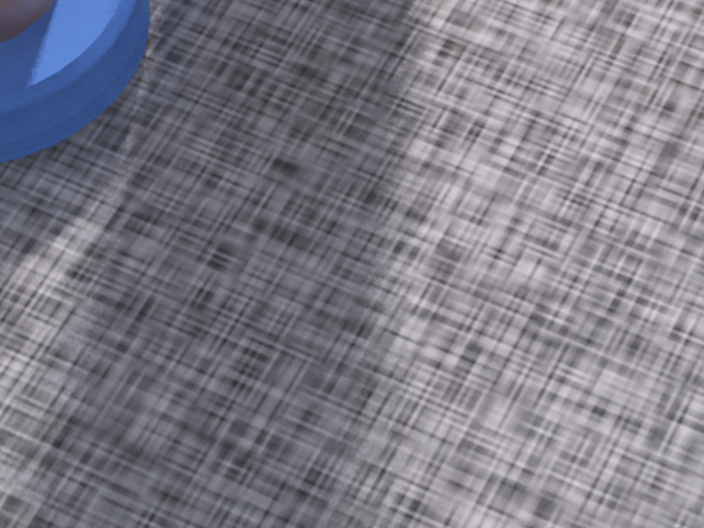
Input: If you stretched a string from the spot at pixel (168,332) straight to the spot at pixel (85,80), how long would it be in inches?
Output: Straight line: 3.8 in.
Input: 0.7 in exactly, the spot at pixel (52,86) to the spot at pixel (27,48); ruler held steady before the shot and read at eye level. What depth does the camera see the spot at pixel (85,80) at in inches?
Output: It's 33.5 in away.
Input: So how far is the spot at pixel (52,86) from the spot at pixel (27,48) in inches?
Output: 0.7 in
